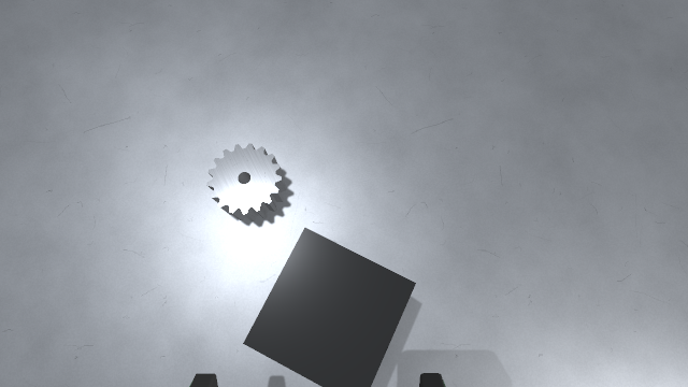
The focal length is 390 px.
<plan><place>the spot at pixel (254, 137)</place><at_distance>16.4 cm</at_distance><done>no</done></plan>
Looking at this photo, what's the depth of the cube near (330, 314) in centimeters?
Around 14.7 cm

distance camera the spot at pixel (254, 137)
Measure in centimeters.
Around 21.9 cm

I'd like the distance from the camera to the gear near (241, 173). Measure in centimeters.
Around 19.4 cm

